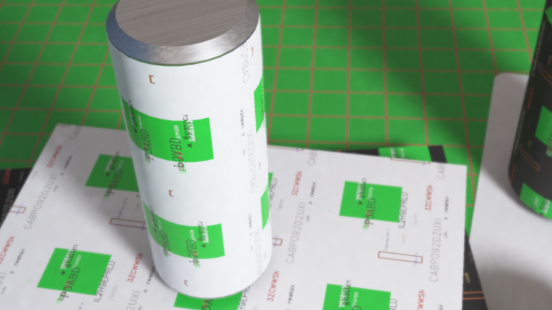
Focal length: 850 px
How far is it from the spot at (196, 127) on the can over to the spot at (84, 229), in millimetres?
Roughly 129 millimeters.
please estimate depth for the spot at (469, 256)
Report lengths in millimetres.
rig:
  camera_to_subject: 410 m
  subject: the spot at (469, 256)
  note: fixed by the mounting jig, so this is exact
About 406 millimeters, going by the photo. Is 410 m a typo?
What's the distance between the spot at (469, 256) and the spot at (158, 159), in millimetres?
Roughly 175 millimeters.
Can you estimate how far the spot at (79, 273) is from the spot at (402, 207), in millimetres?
Roughly 152 millimeters.
